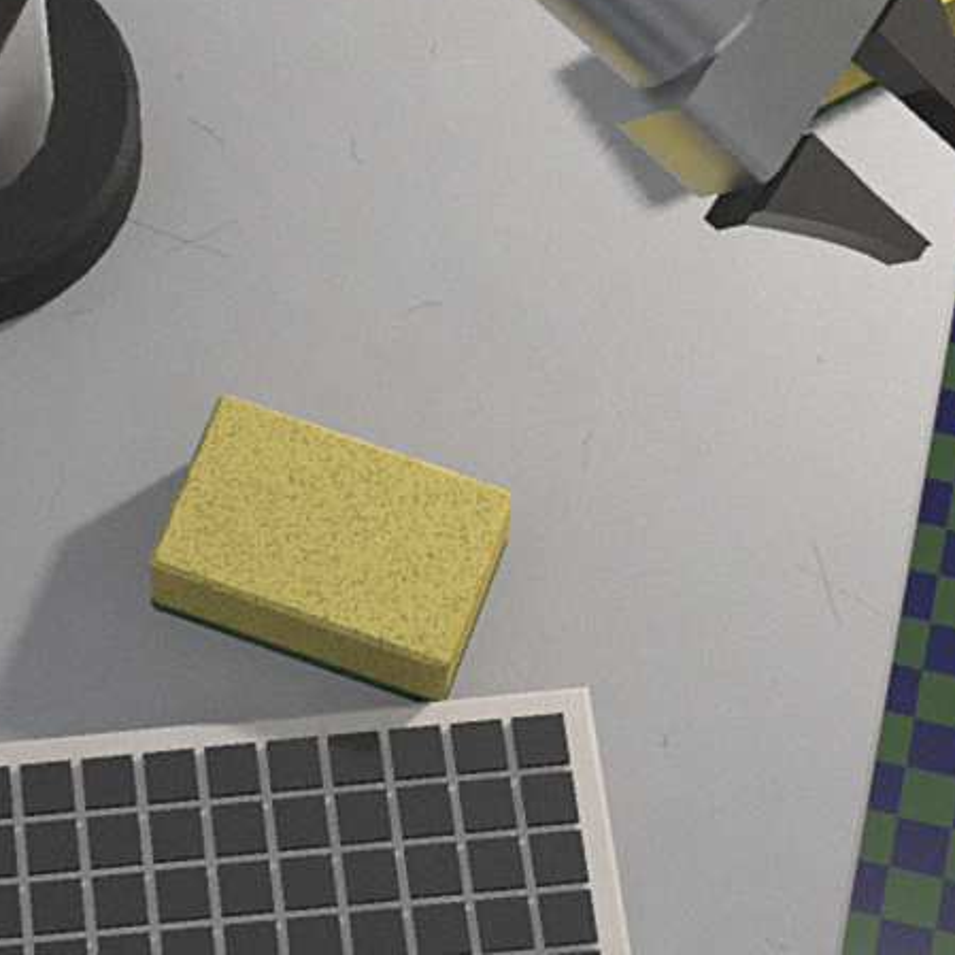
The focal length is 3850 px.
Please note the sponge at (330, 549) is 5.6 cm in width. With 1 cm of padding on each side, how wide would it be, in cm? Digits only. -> 7.6
